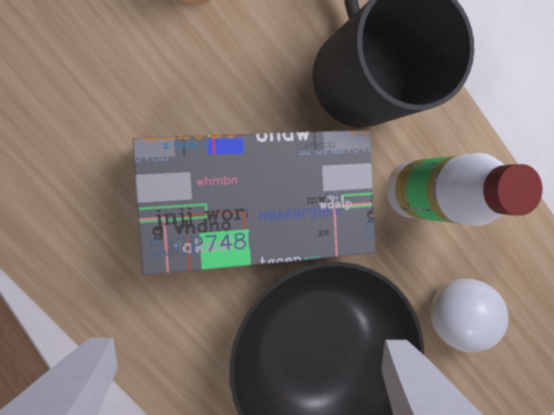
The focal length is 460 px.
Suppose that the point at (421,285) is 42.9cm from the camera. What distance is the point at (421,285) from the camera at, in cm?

42.9 cm

